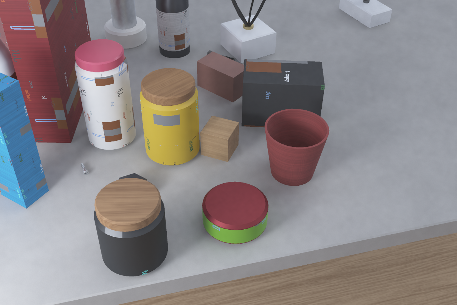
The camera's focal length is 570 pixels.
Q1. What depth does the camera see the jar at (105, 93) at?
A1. 78.7 cm

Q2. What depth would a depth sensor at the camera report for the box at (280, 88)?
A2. 85.6 cm

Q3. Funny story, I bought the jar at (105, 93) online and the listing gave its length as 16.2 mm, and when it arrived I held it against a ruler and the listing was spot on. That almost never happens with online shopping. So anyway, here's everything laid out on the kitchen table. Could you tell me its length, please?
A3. About 16.2 cm, going by the photo. Is 16.2 mm a typo?

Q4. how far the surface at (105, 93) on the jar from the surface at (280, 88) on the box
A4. 25.6 cm

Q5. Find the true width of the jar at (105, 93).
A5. 7 cm

